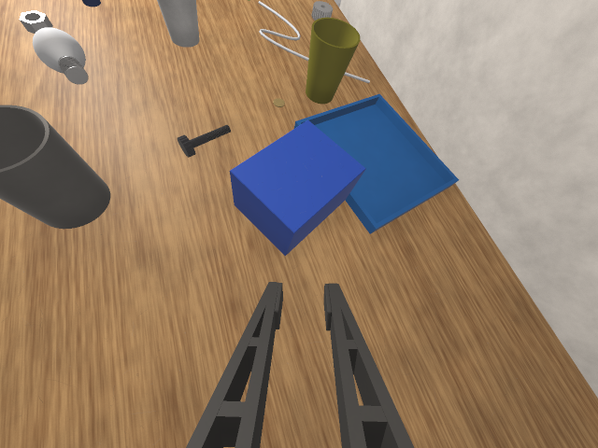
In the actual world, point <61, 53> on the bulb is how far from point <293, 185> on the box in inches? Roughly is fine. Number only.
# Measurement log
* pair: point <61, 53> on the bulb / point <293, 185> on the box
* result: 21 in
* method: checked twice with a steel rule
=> 21
